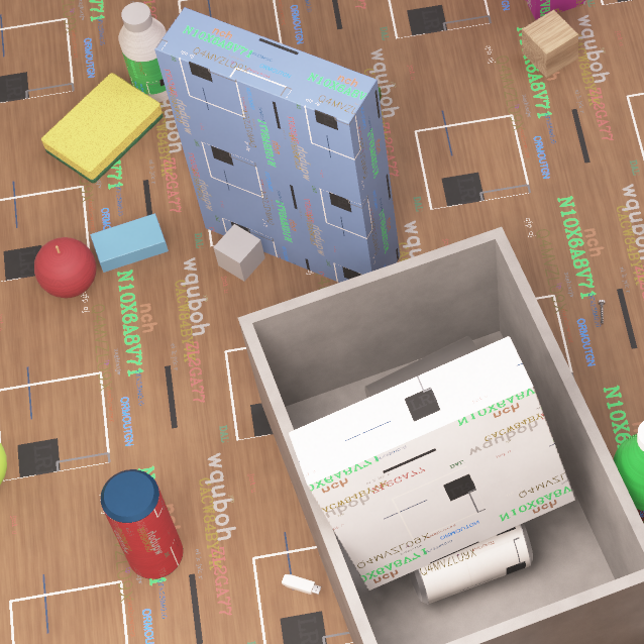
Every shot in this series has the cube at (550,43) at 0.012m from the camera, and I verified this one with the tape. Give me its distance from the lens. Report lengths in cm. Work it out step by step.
0.012m can't be right, so I'll go by the picture.
Real size ≈ 5.8 cm
Opposite edges: (527, 57), (573, 29)
Size in pixels = sqrt((573 - 527)^2 + (57 - 29)^2) = 54 px
Focal length ≈ 1930 px
Distance = focal length * real size / size in pixels = 1930 * 5.8 / 54 = 207.3 cm
